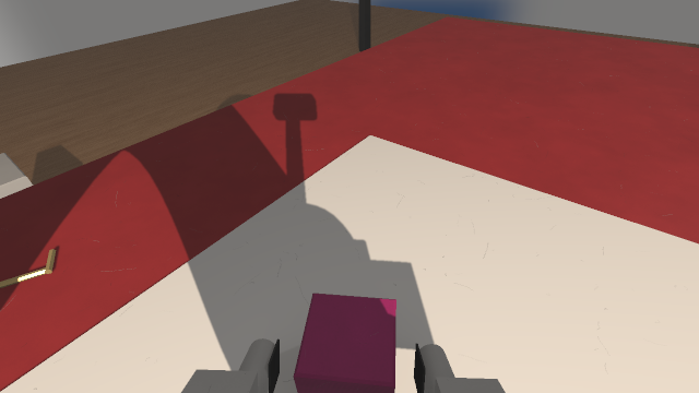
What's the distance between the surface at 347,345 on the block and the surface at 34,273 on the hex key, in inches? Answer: About 9.4 in apart.
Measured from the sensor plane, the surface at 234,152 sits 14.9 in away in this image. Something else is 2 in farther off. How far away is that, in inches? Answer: That would be 16.9 in.
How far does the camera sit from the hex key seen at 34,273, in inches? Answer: 9.8 in from the camera.
